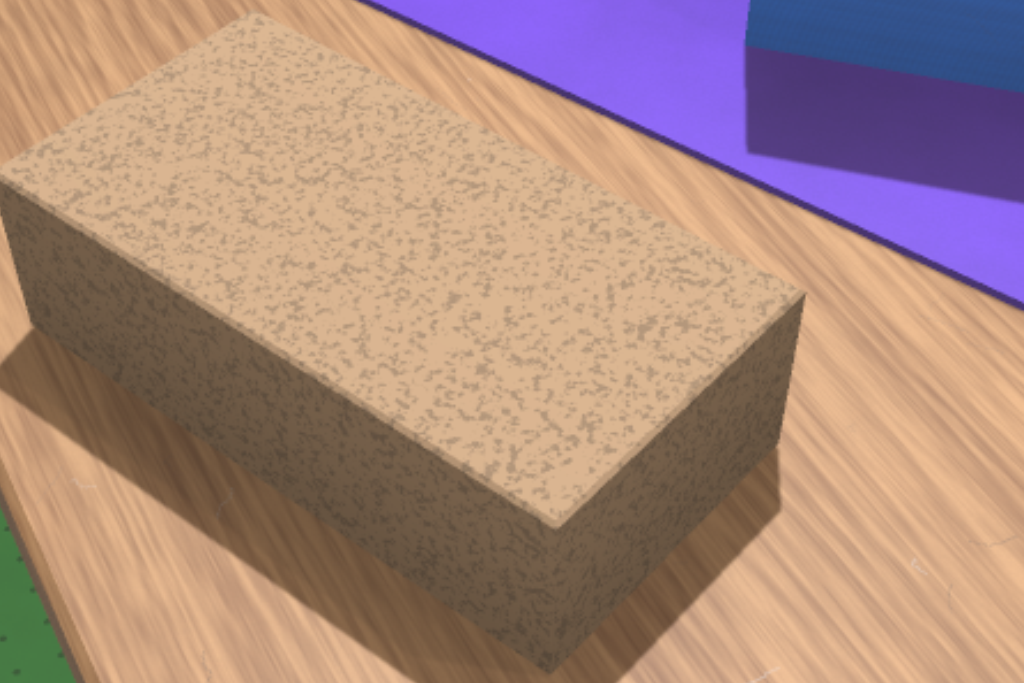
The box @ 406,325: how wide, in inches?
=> 2.8 inches
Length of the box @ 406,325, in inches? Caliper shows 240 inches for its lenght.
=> About 5.1 inches, going by the photo. Is 240 inches a typo?
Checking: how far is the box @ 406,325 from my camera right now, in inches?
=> 10.6 inches
